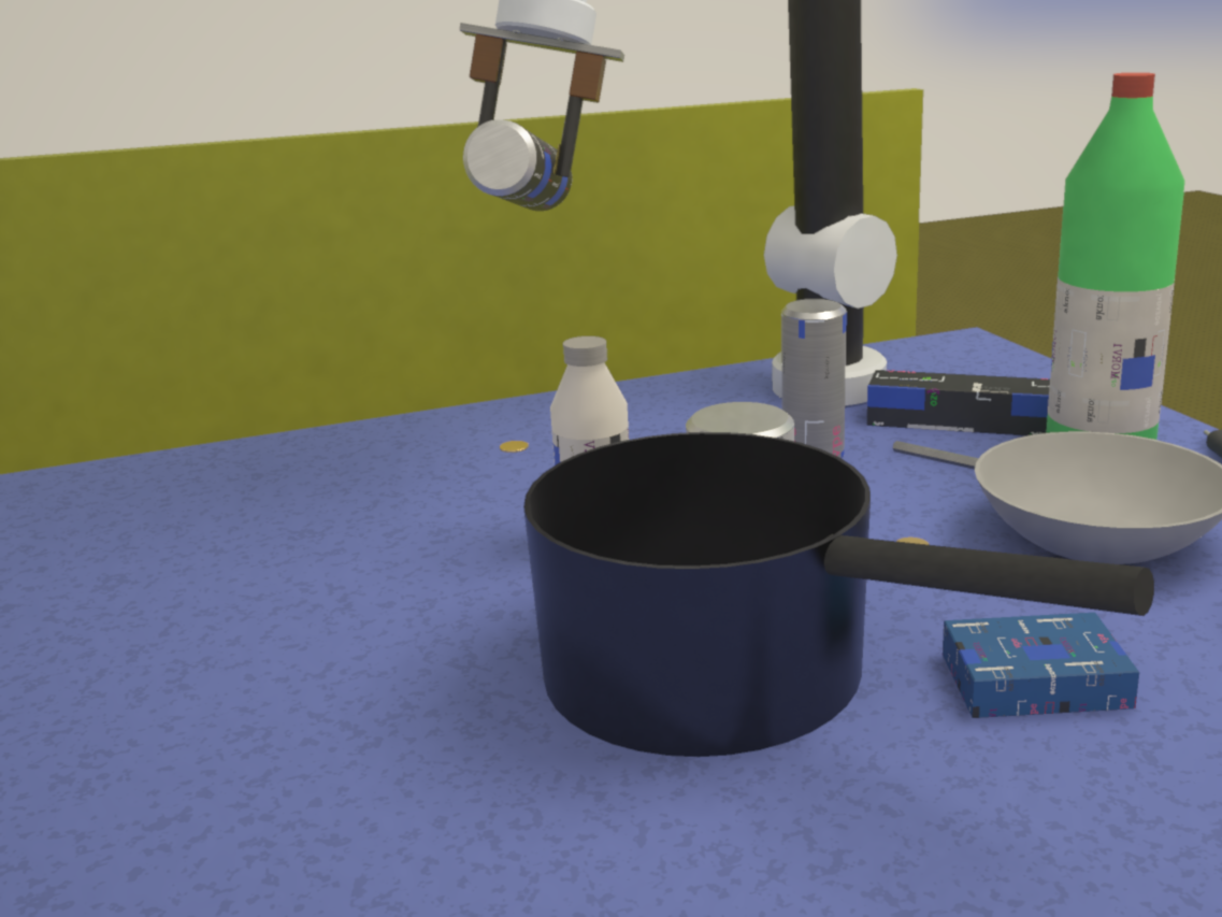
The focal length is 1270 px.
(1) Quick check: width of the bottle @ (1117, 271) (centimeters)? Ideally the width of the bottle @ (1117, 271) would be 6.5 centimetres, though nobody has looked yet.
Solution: 8.6
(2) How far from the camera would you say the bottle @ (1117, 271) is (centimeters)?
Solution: 96.9
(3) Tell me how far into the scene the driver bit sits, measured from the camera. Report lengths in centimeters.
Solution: 107.6
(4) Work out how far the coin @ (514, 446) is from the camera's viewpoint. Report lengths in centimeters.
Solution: 113.8
